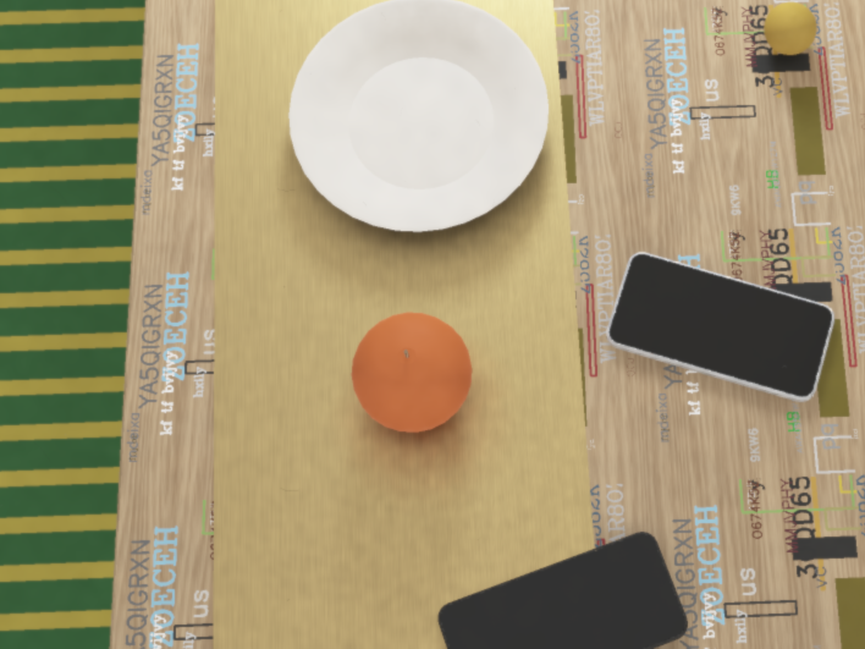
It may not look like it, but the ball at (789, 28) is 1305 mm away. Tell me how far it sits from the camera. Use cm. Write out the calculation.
Depth = 130.5 cm (your figure)
So the depth is 130.5 cm.
